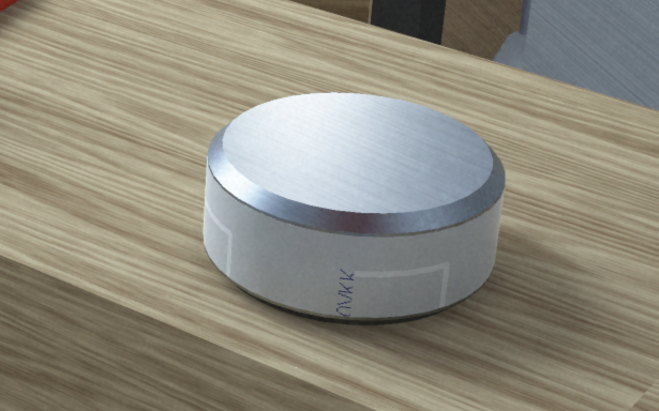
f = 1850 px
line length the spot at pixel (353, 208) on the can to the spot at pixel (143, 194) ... 97 mm
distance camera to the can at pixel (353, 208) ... 493 mm
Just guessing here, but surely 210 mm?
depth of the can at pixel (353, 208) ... 493 mm
